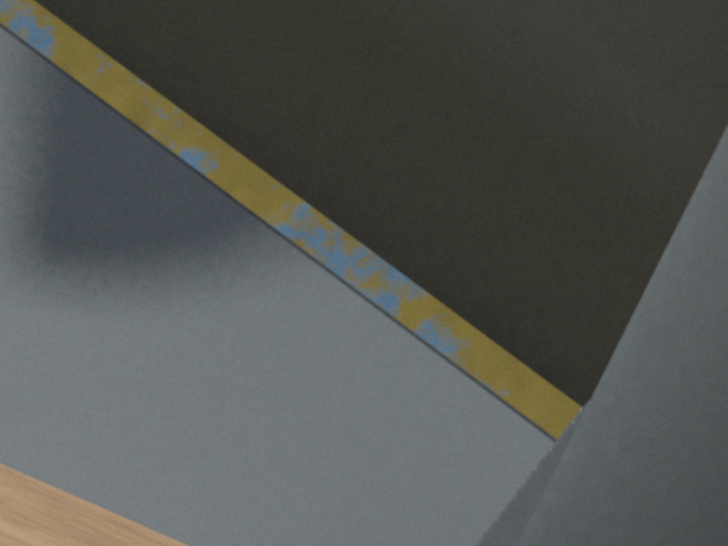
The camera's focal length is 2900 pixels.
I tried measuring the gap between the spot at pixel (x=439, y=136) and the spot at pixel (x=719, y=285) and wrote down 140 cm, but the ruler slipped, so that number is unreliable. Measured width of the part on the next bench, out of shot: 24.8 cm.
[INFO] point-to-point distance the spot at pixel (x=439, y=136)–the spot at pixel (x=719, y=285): 128.4 cm
